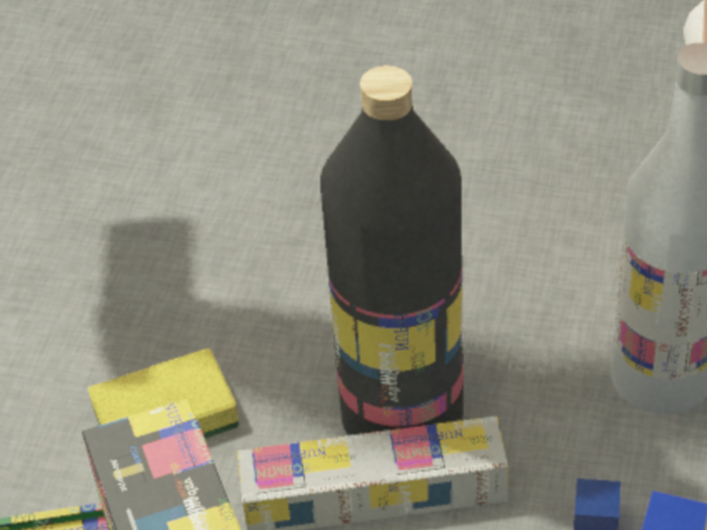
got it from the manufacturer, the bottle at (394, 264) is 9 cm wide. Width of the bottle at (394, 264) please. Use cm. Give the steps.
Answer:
Physical size = 9.0 cm, as given
Answer: 9.0 cm
